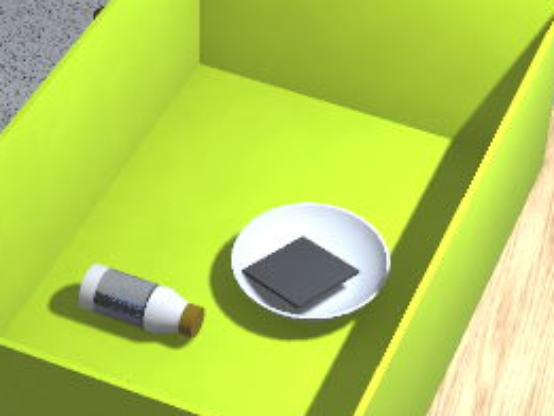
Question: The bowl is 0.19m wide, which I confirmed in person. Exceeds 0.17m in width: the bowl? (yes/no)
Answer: Yes.

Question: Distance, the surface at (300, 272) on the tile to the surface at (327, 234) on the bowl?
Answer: Straight line: 0.09m.

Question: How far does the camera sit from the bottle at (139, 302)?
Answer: It's 2.06m away.

